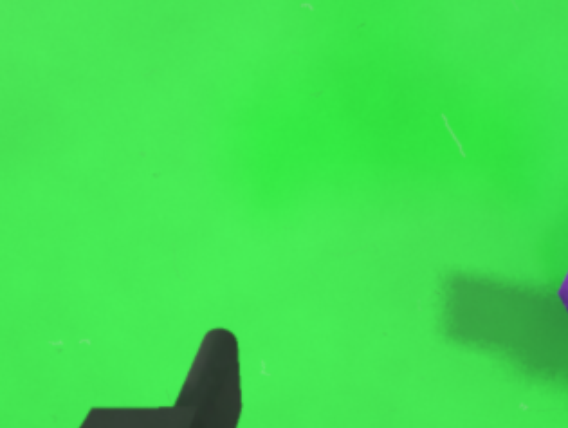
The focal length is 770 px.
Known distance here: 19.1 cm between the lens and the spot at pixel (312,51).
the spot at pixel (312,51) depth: 19.1 cm.
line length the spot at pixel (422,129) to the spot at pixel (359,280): 4.6 cm.
